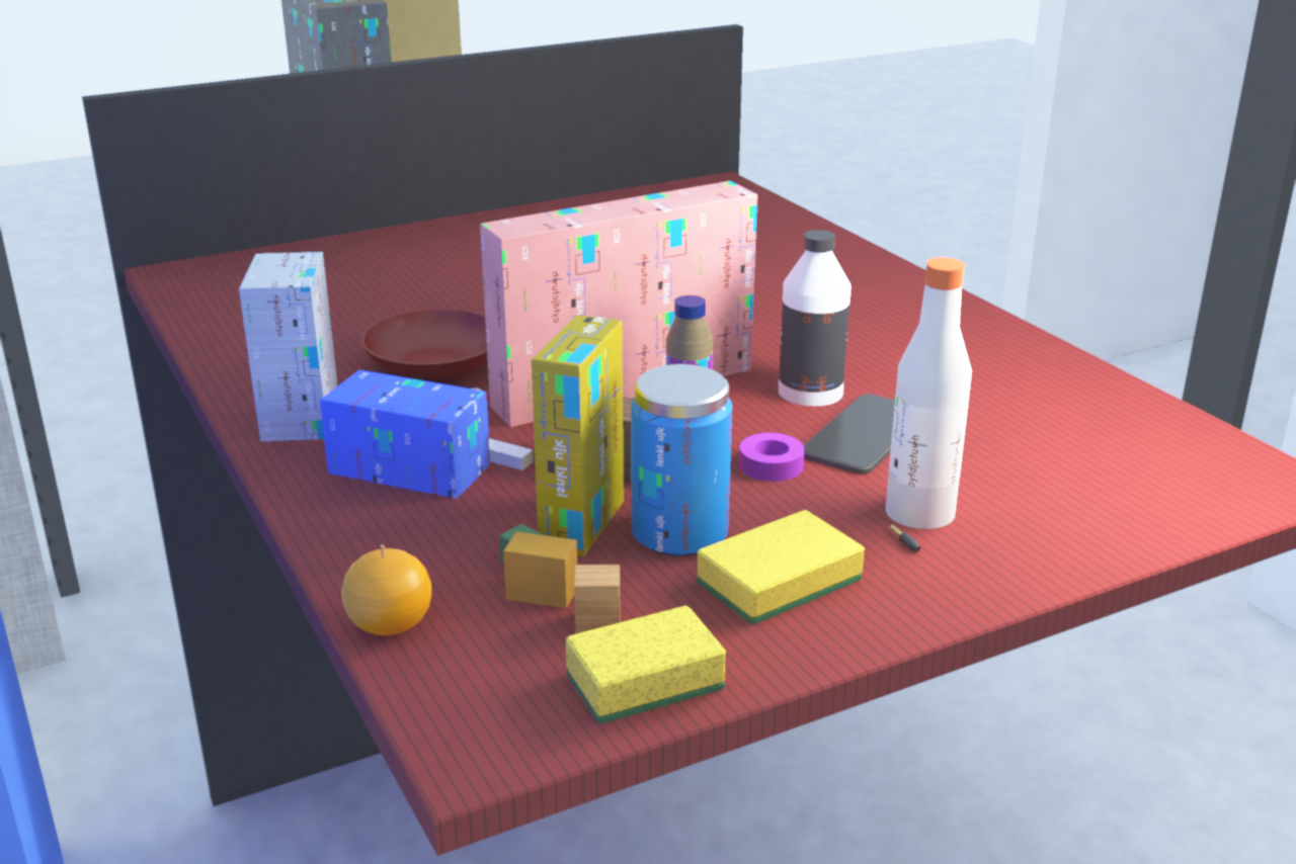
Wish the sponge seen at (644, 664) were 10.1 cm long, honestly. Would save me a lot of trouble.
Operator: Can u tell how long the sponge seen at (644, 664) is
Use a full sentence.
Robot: The overall length of the sponge seen at (644, 664) works out to 10.8 cm.
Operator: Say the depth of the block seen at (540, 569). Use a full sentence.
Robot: The block seen at (540, 569) is at a depth of 110.4 cm.
